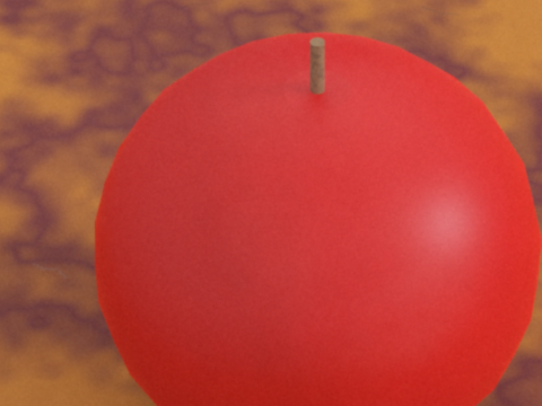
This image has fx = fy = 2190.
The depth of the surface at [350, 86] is 37.7 cm.
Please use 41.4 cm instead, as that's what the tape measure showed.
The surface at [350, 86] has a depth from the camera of 41.4 cm.
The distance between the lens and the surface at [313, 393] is 40.3 cm.
